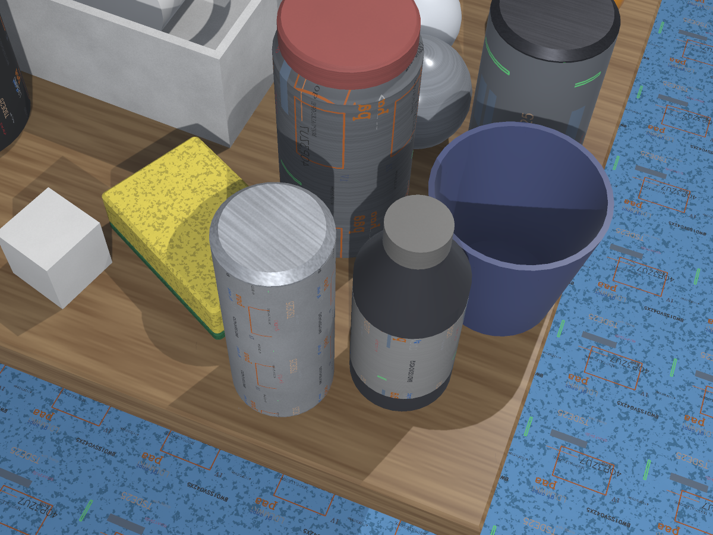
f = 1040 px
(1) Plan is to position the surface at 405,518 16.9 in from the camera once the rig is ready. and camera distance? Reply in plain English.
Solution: Close to 20.7 in.
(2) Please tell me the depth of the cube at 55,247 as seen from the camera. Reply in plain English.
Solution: It's 21.1 in away.
